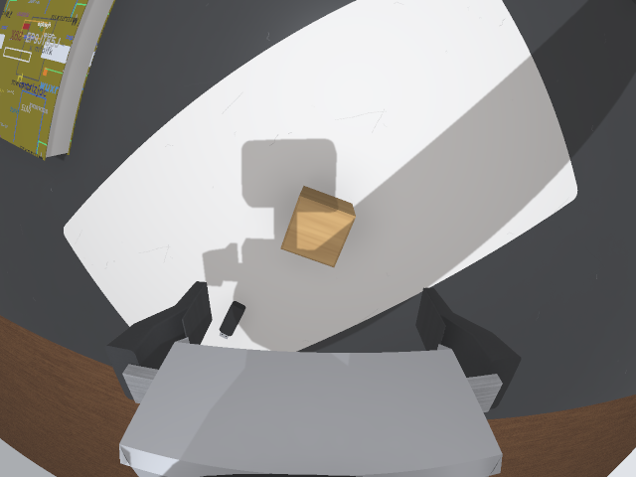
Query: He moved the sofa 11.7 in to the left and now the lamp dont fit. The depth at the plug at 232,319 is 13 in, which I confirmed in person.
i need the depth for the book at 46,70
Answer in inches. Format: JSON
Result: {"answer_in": 8.3}
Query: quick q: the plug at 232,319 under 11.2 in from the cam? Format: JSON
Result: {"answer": false}
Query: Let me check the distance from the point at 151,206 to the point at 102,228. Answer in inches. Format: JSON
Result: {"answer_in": 3.1}
